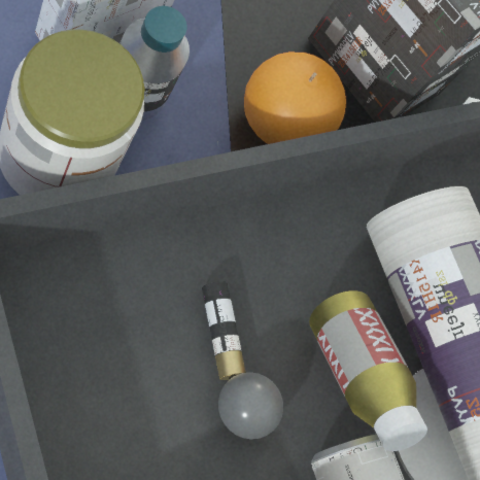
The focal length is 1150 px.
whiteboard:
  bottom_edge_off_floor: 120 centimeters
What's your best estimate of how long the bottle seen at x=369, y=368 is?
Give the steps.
Depth ≈ 75.9 cm
Opposite edges: (330, 296), (410, 445)
Span in the image = √((410 − 330)² + (445 − 296)²) = 169 px
Real span = depth × span in the image / focal length = 75.9 × 169 / 1150 = 11.2 cm
